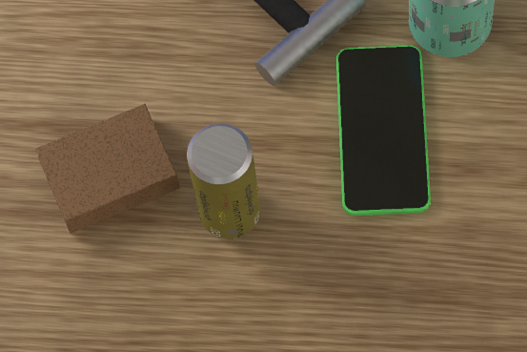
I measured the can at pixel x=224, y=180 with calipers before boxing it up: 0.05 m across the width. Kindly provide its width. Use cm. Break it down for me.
Actual size = 5.0 cm (given)
There's nothing to calculate: the width is 5.0 cm.
